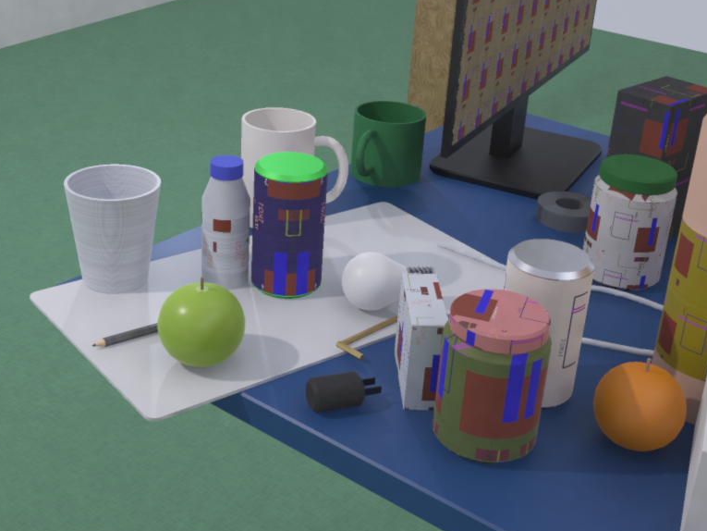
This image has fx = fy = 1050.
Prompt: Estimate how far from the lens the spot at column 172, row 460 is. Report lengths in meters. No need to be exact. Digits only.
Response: 2.05

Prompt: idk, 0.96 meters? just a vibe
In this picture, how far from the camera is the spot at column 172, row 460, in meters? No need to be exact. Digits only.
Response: 2.05

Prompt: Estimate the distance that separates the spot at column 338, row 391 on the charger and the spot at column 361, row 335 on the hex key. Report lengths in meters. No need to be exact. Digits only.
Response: 0.11

